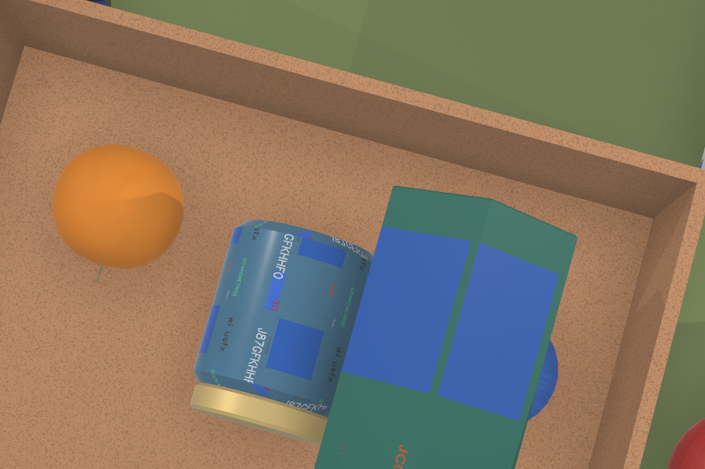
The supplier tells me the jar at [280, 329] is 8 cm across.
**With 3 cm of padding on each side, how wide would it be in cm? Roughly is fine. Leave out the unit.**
14

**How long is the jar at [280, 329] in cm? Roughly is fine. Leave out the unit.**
11

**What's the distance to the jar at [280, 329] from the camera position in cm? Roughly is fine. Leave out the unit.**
99

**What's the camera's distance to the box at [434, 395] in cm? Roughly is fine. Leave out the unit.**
93

